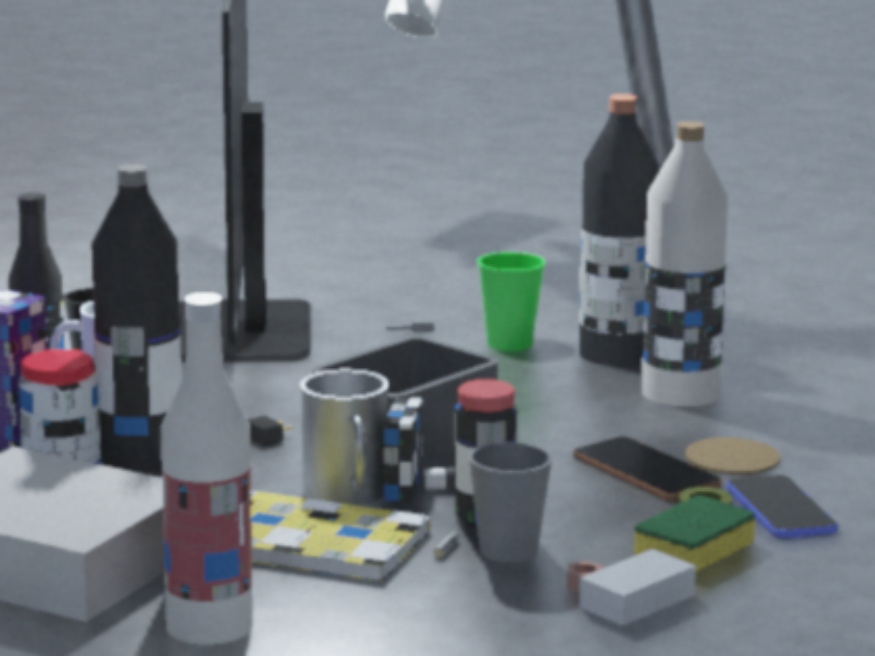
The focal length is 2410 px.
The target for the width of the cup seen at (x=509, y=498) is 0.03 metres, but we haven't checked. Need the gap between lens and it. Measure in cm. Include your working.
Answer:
Real size: about 6.4 cm
Opposite edges: (476, 501), (544, 501)
Apparent size = 544 - 476 = 68 px
Depth = focal length * real size / apparent size = 2410 * 6.4 / 68 = 226.8 cm
